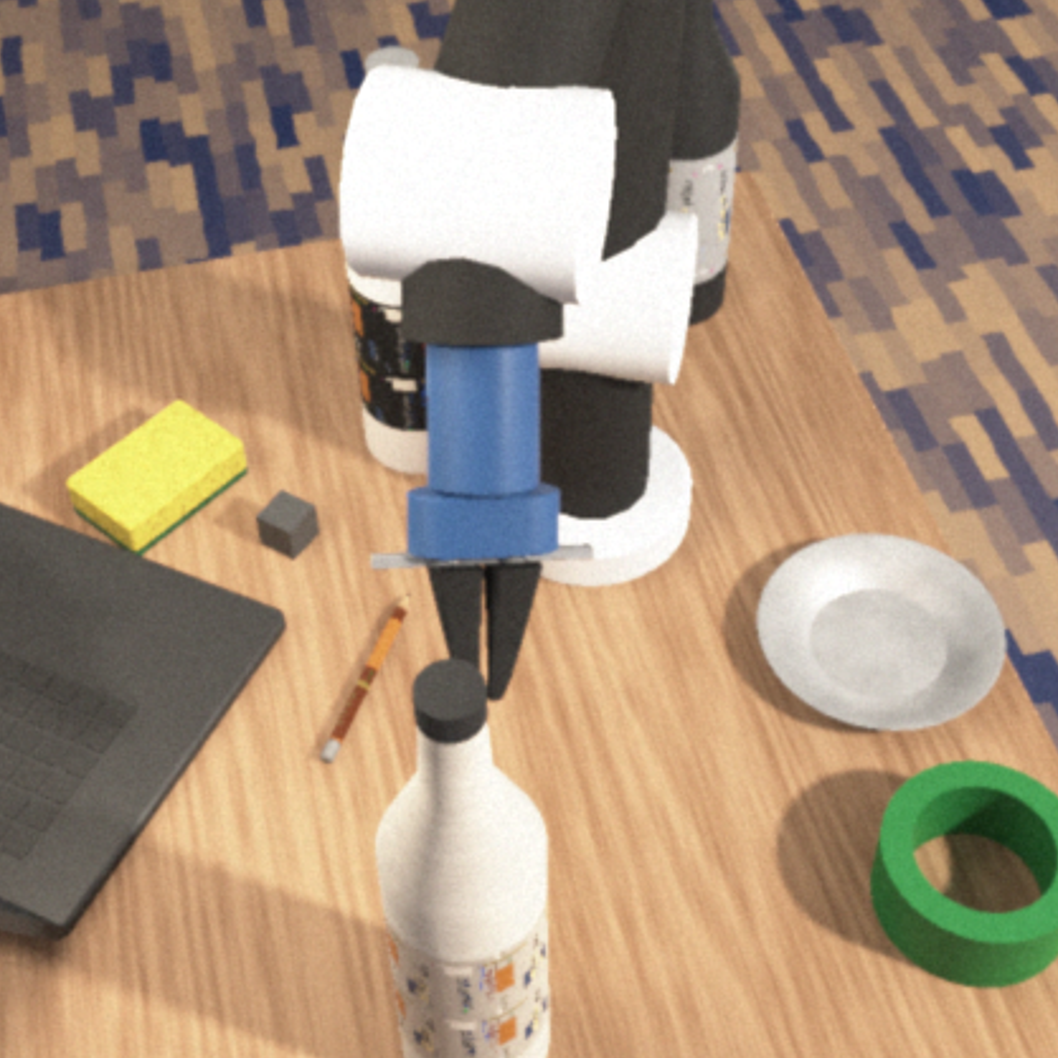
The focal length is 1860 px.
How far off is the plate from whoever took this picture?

Depth: 113.2 cm.

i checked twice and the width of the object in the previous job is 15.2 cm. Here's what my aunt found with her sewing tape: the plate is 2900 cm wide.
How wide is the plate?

That 2900 cm doesn't fit this picture. I'd estimate 14.6 cm.

